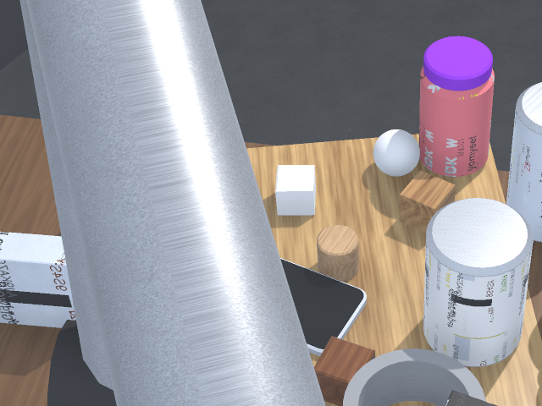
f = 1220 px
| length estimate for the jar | 12cm |
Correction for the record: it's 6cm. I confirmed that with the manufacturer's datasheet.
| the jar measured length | 6cm |
